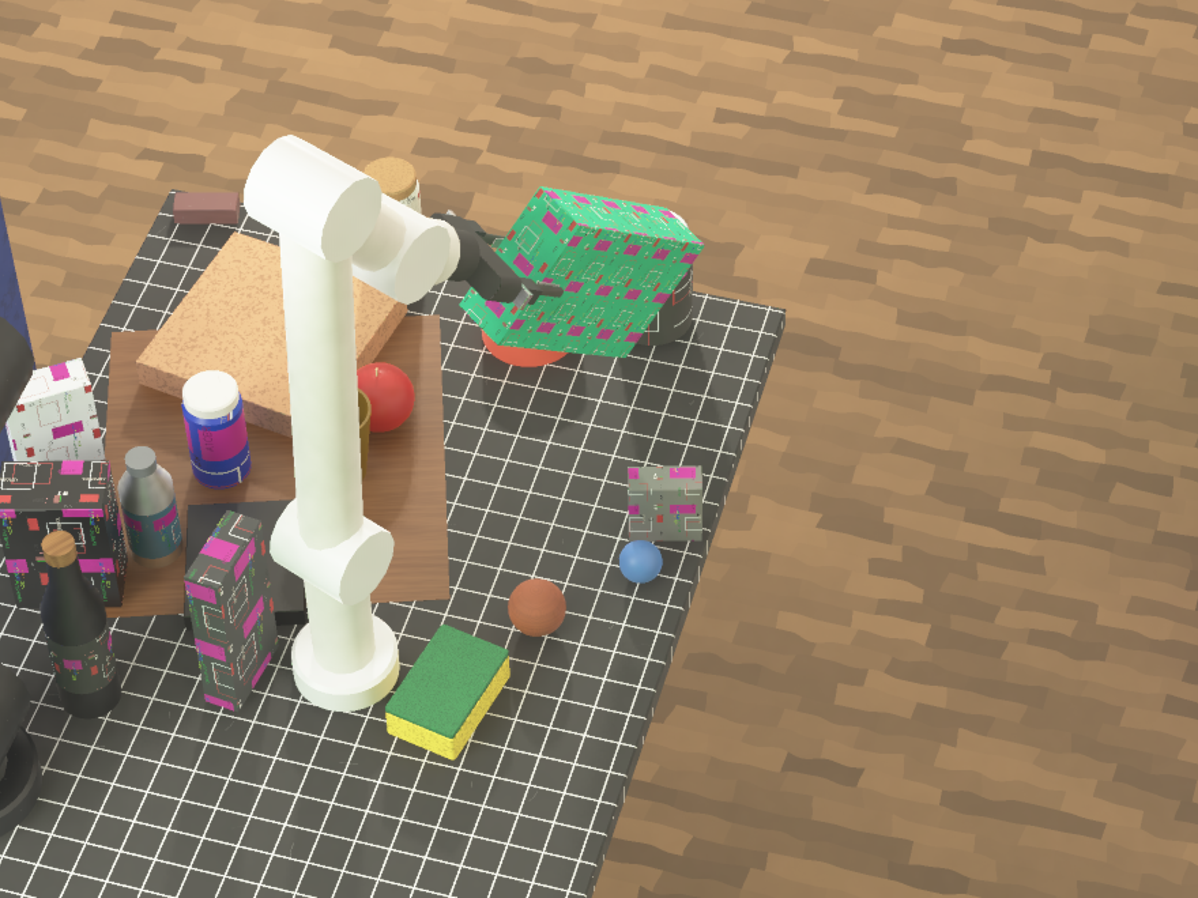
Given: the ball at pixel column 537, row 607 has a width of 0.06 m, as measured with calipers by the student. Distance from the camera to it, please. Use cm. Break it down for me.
Actual span = 6.0 cm (as stated)
Opposite edges: (508, 607), (565, 607)
Span in pixels = 565 - 508 = 57 px
Focal length: about 3290 px
Distance from the camera = focal length * actual span / span in pixels = 3290 * 6.0 / 57 = 346.3 cm
